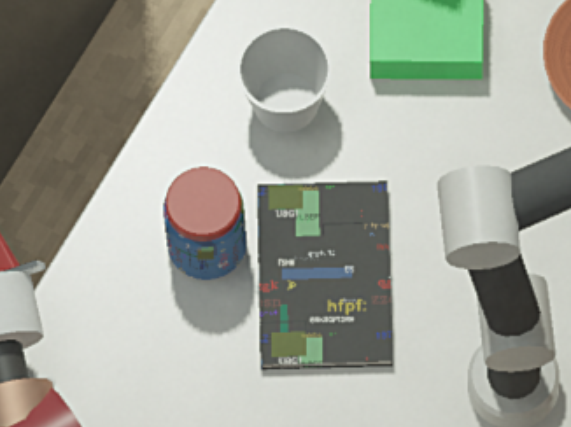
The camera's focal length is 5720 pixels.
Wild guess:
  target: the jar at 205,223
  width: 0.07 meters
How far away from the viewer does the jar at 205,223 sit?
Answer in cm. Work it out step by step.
True size ≈ 6.9 cm
Opposite edges: (166, 226), (244, 219)
Size in the image = √((244 - 166)² + (226 - 219)²) = 78 px
Depth = focal length × true size / size in the image = 5720 × 6.9 / 78 = 506.0 cm
